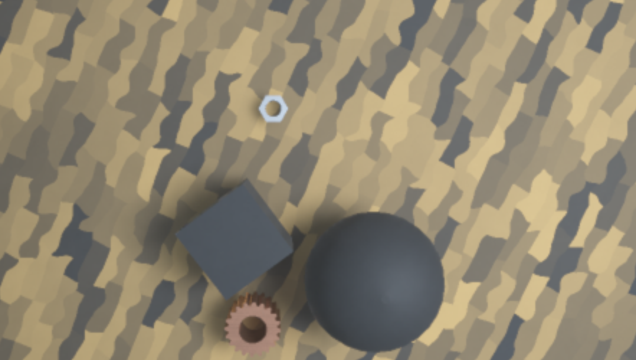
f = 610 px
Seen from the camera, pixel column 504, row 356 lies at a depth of 336 mm.
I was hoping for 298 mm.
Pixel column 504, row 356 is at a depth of 336 mm.
